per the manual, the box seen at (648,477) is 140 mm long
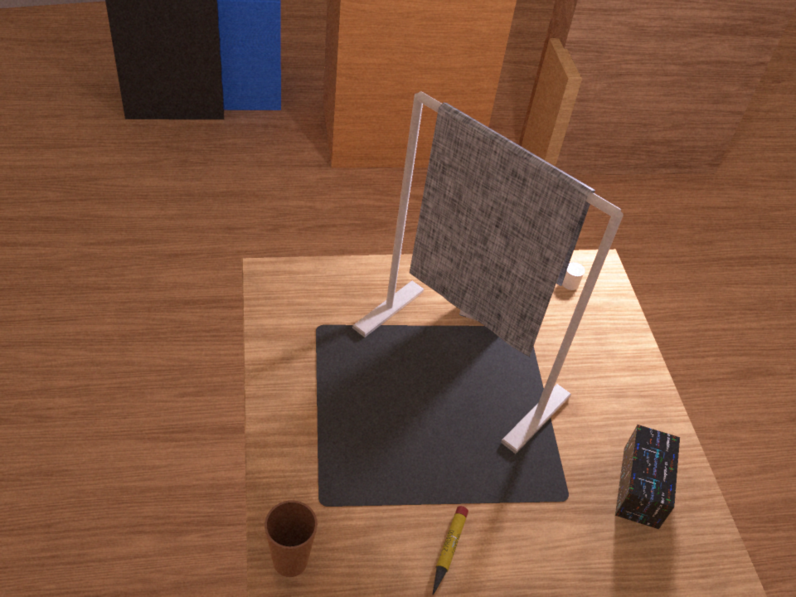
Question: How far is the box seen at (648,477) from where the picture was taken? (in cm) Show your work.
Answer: Real span: about 14.0 cm, as given
Edge pixels: (642, 523), (655, 430)
Span in pixels = sqrt((655 - 642)^2 + (523 - 430)^2) = 94 px
Focal length: about 830 px
Depth = focal length * real span / span in pixels = 830 * 14.0 / 94 = 123.6 cm
